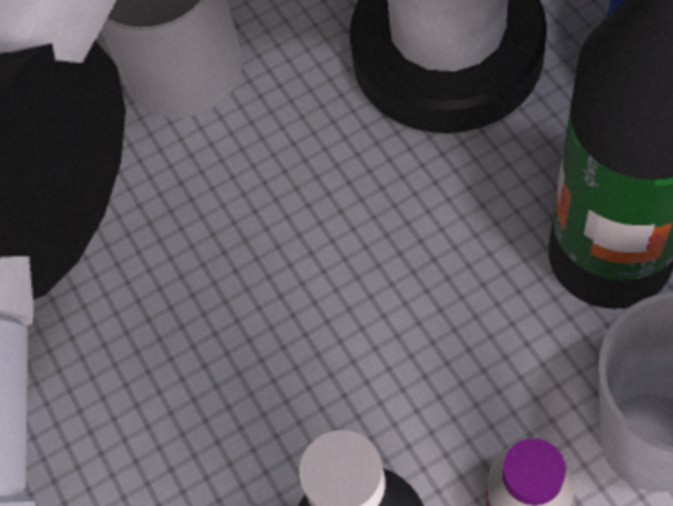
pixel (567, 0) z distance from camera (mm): 777
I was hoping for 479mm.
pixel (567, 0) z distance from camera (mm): 777
